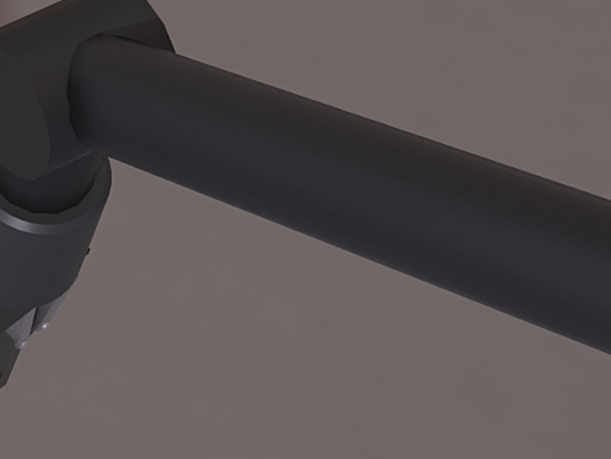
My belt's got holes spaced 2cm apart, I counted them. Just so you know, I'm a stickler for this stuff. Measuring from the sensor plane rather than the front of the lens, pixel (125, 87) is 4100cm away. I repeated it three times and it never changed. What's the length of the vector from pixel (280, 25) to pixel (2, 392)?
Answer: 67.8cm
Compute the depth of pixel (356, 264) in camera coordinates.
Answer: Roughly 258.4cm.
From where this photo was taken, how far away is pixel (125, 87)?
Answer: About 95.2cm, going by the photo. Is 4100cm a typo?
